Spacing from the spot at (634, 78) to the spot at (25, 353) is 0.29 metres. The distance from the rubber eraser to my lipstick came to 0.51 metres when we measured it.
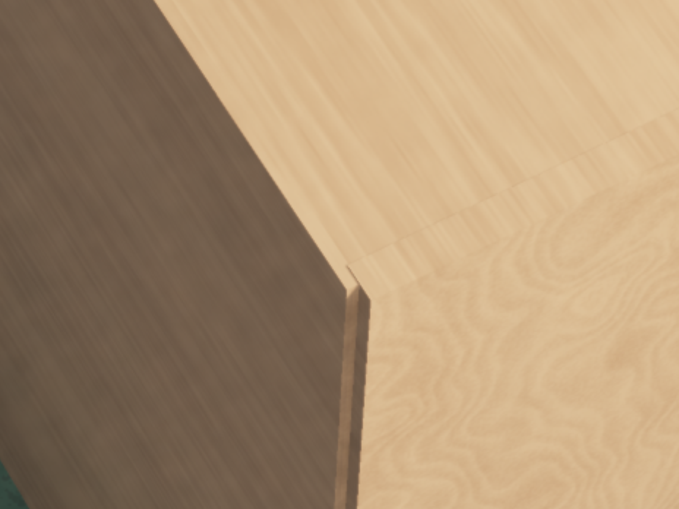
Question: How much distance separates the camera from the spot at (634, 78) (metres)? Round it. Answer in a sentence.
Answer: That's 0.81 metres.

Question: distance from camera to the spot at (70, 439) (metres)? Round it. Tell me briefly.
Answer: 1.05 metres.

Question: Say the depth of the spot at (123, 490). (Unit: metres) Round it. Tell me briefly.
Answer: Depth: 1.02 metres.

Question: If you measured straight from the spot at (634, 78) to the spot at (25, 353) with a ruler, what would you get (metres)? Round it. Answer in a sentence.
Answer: It's 0.29 metres.

